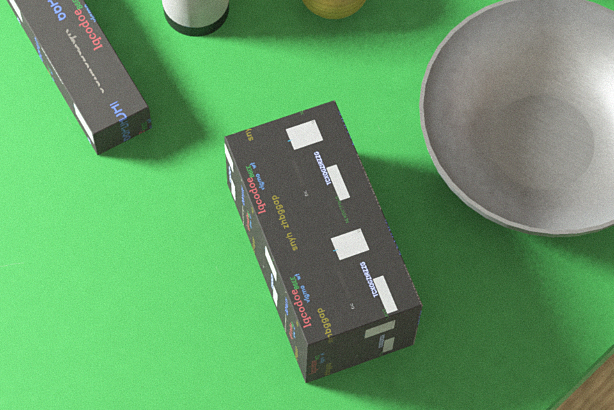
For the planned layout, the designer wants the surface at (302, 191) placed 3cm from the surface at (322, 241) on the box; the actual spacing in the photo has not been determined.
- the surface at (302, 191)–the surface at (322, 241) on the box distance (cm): 4
